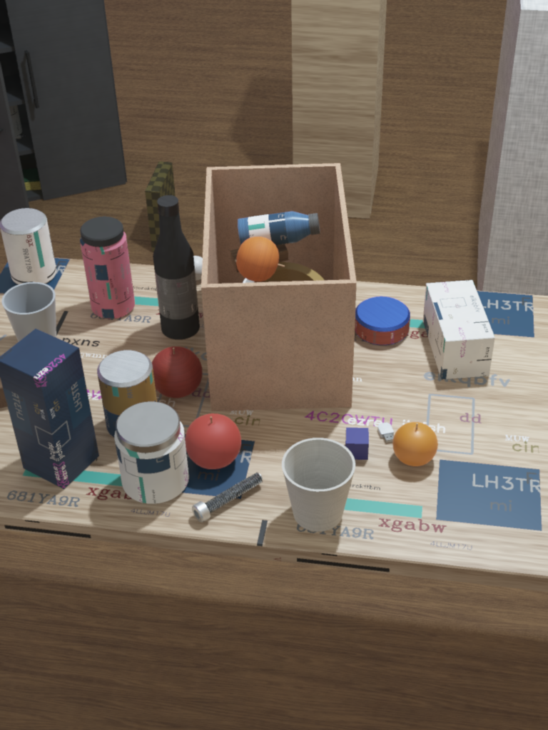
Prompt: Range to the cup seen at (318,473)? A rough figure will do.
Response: about 1.4 m

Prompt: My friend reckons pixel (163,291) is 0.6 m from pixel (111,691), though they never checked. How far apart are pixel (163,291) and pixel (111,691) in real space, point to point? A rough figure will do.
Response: about 0.8 m

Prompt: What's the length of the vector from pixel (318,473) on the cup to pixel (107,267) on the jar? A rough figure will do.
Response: about 0.5 m

